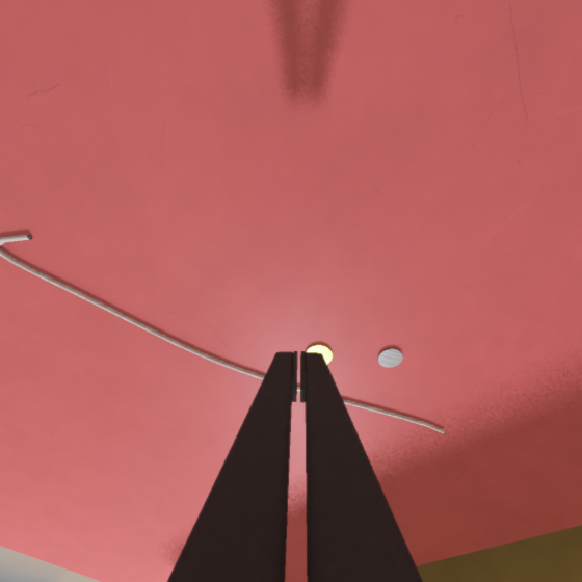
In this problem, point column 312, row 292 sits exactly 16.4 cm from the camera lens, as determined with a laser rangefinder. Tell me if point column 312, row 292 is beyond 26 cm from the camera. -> no
